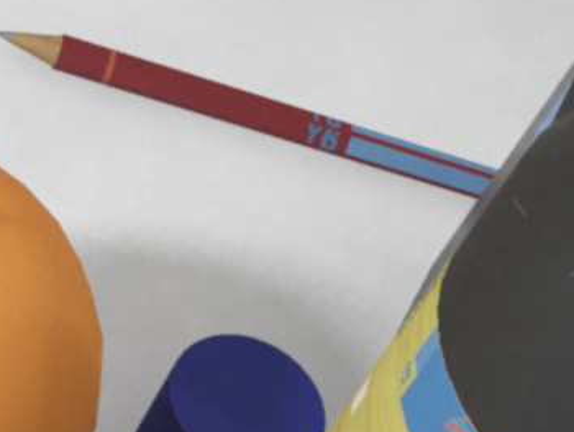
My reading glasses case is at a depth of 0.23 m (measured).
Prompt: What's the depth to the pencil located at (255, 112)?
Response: That's 0.428 m.

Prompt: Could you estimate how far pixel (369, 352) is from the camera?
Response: About 0.404 m from the camera.

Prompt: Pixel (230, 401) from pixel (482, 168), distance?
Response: I'd say 0.119 m.

